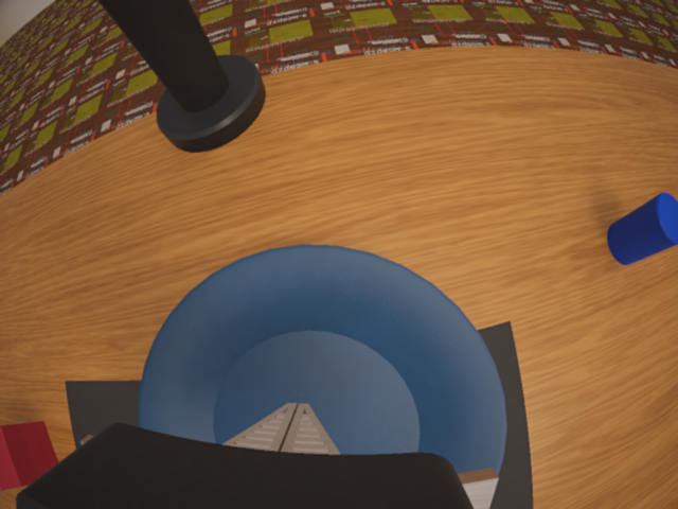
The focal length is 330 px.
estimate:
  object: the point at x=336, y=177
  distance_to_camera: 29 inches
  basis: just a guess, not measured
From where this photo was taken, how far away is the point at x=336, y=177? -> 8.1 inches
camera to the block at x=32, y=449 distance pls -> 5.8 inches
